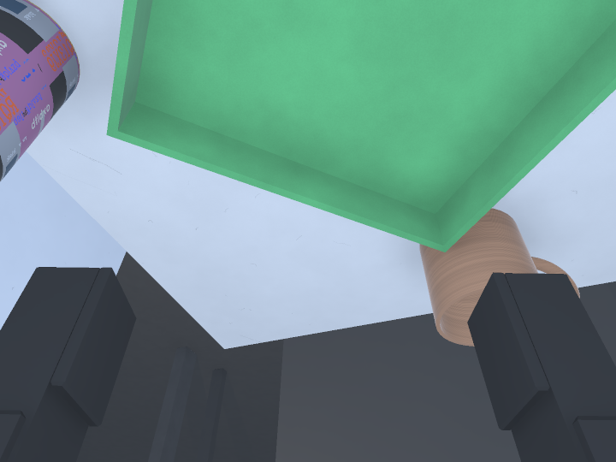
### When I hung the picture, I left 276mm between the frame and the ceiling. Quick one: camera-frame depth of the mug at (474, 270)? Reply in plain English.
Maybe 296mm.

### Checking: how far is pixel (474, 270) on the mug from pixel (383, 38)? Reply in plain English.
Close to 163mm.

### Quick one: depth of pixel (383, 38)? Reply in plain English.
Pixel (383, 38) sits about 240mm away.

